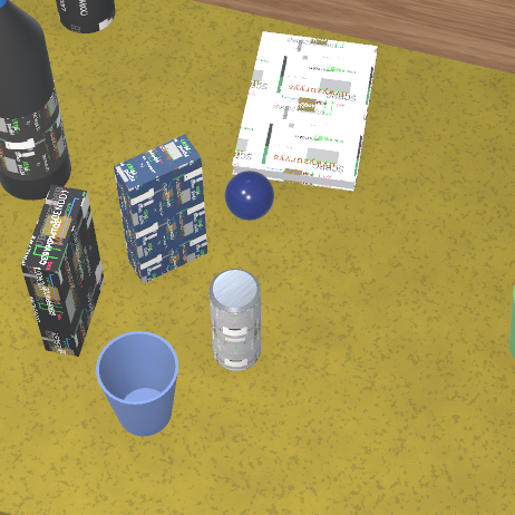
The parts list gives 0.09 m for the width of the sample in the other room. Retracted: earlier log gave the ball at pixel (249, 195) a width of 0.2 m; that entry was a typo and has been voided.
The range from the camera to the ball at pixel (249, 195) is 1.47 m.
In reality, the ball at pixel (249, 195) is 0.06 m wide.
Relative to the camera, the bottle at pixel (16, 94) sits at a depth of 1.37 m.
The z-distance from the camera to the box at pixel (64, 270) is 1.29 m.
